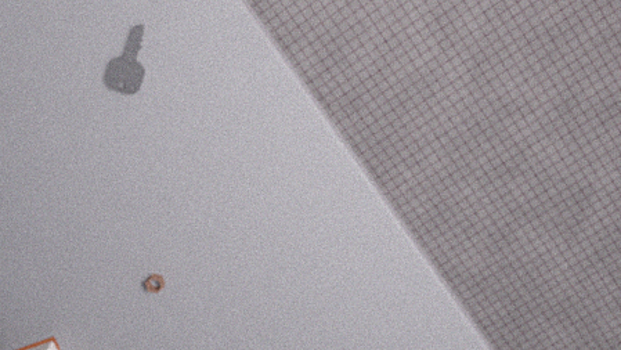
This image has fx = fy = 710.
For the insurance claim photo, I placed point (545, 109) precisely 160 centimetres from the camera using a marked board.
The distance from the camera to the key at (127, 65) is 49.8 centimetres.
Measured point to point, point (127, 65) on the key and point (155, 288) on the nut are 17.7 centimetres apart.
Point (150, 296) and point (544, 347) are 146 centimetres apart.
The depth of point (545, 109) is 160 centimetres.
